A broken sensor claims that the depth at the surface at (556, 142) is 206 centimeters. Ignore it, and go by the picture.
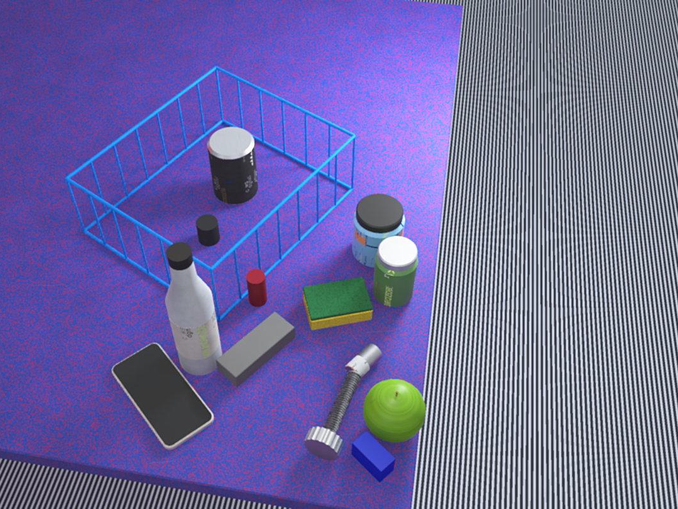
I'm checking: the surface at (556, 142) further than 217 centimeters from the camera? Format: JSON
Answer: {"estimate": true}
